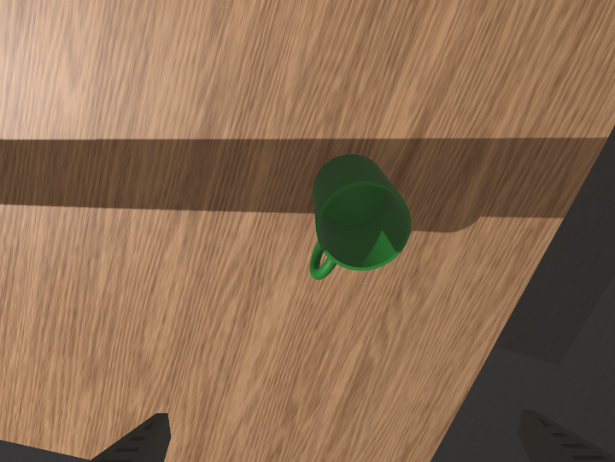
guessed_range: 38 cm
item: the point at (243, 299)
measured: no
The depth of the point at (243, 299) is 51 cm.
